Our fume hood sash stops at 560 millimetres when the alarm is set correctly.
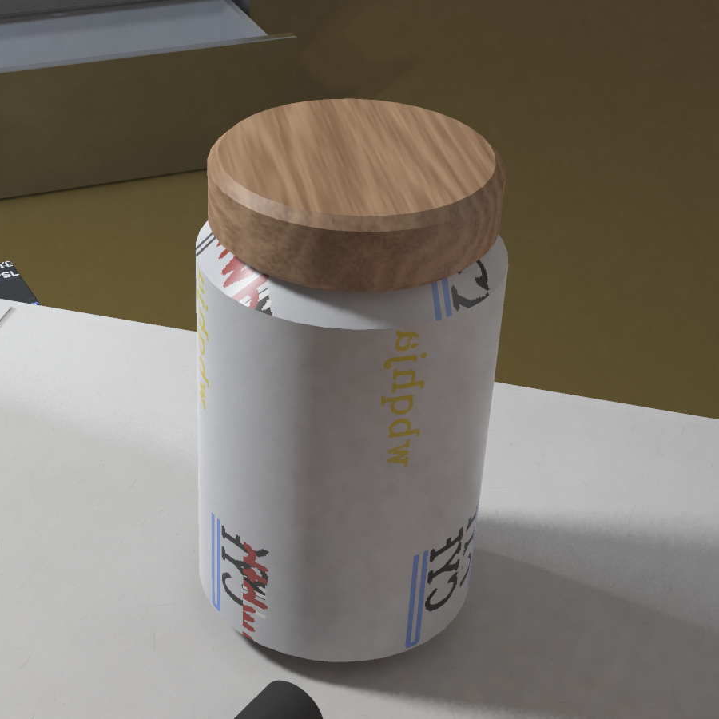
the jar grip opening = 58 millimetres.
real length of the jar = 114 millimetres.
